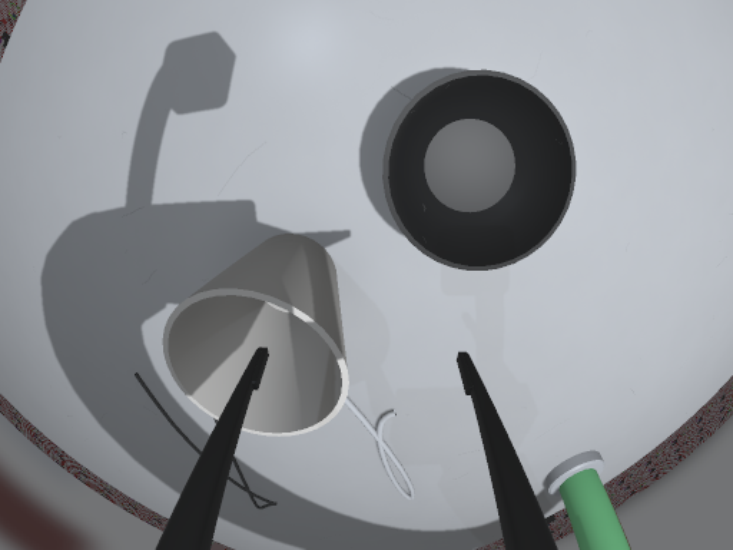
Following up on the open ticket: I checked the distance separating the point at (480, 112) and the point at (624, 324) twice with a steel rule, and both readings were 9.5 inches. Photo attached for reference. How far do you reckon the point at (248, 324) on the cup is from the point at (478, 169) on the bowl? 7.1 inches
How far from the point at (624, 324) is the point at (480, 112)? 9.5 inches
